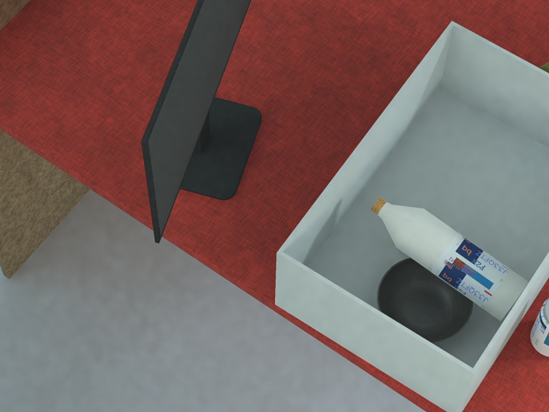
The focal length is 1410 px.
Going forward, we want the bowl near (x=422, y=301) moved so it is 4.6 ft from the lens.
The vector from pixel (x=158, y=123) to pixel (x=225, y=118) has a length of 1.8 ft.
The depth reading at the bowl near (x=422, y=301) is 8.7 ft.
